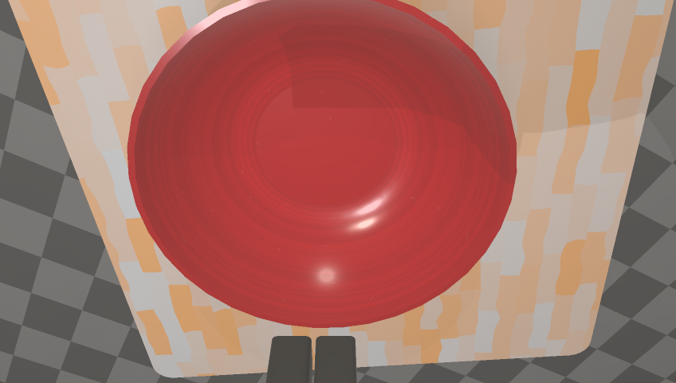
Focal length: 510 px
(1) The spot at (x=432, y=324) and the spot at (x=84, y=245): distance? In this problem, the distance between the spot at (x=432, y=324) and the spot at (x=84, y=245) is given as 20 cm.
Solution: 20 cm.
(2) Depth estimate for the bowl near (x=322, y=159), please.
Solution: 23.9 cm.
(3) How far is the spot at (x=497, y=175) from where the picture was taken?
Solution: 20.5 cm.
